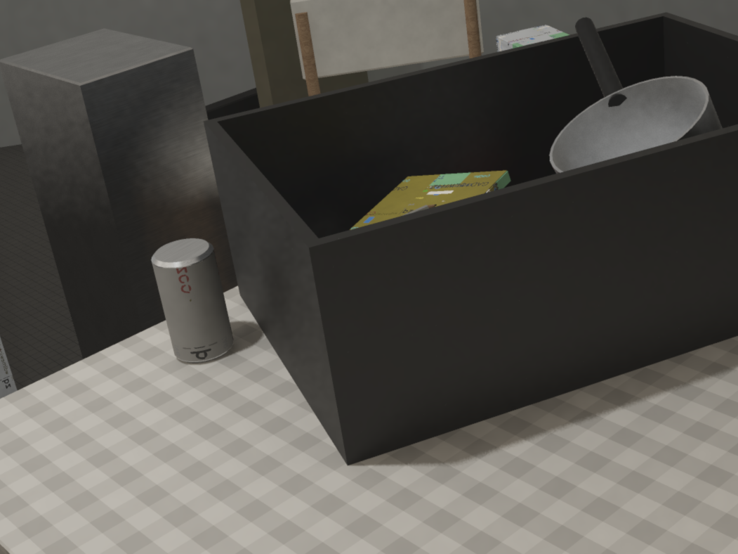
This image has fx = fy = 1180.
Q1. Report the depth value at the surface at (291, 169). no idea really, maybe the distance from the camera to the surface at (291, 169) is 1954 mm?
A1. 1364 mm

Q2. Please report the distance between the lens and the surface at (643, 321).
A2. 1126 mm

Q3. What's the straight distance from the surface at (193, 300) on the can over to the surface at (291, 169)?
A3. 213 mm

